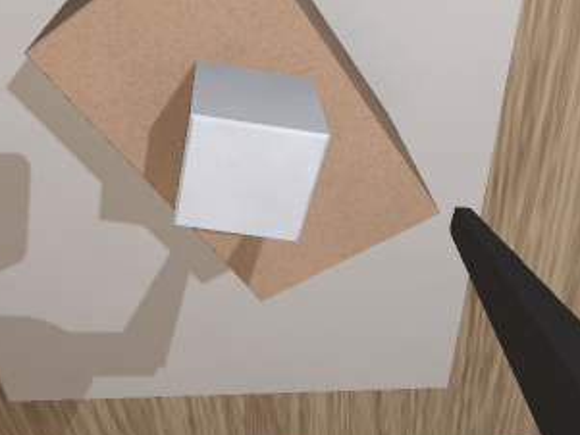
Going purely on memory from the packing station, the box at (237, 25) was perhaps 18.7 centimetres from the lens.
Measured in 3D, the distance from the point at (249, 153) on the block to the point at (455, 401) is 36.4 centimetres.
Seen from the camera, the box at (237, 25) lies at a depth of 18.4 centimetres.
